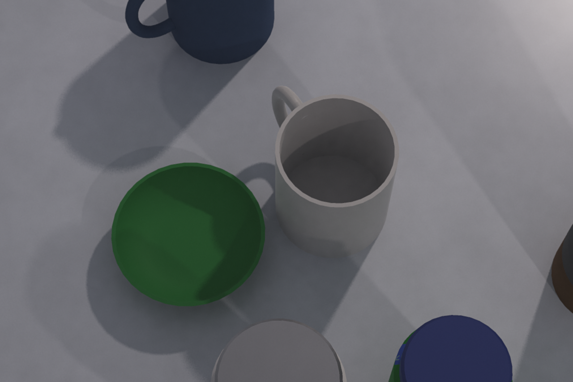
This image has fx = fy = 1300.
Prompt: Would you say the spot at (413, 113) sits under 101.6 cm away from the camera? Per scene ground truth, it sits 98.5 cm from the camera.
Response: yes

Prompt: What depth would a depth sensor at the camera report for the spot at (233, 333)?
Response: 91.9 cm from the camera.

